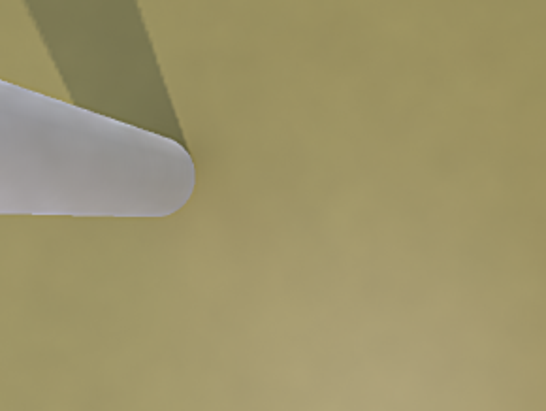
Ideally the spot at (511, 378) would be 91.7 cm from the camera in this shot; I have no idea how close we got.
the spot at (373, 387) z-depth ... 107.9 cm
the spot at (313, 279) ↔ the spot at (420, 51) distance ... 27.8 cm
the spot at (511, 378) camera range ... 105.8 cm
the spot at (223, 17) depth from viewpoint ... 111 cm
